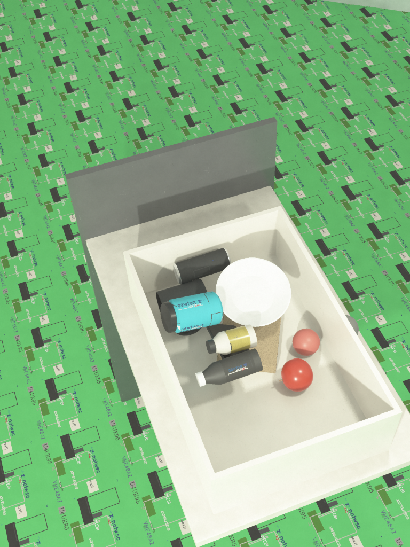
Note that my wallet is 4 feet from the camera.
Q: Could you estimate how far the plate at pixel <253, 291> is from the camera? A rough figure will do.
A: 6 feet
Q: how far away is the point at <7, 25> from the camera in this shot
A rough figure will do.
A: 14 feet
